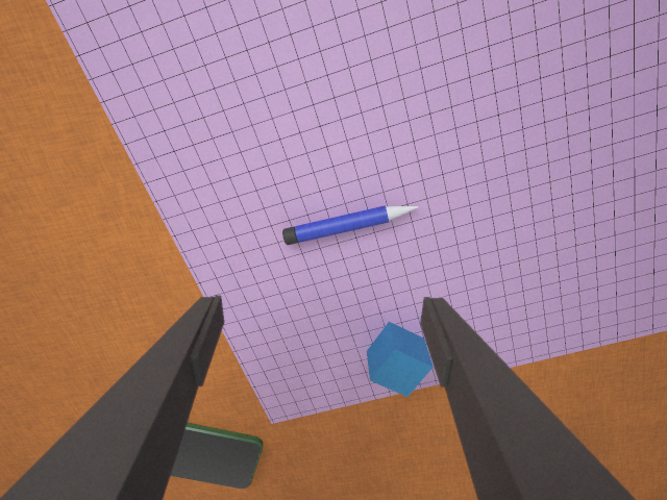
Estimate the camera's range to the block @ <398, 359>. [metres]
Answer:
approx. 0.333 meters
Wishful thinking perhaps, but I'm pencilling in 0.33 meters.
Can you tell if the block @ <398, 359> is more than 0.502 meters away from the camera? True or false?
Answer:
false
